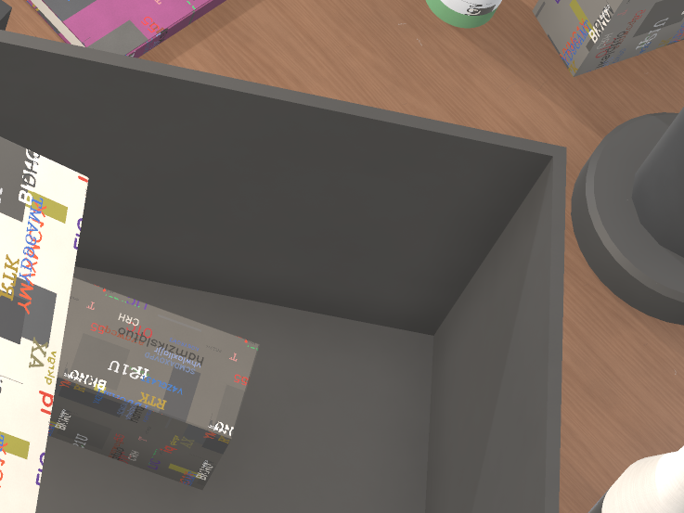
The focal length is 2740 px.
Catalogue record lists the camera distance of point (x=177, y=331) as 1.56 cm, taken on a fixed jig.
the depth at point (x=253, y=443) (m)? 1.62 m
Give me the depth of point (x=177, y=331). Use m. About 1.56 m, going by the photo. Is 1.56 cm a typo?
